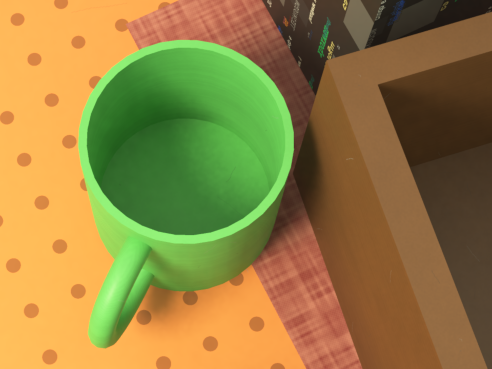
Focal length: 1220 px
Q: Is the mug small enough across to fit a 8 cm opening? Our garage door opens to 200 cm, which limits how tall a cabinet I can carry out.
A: Yep
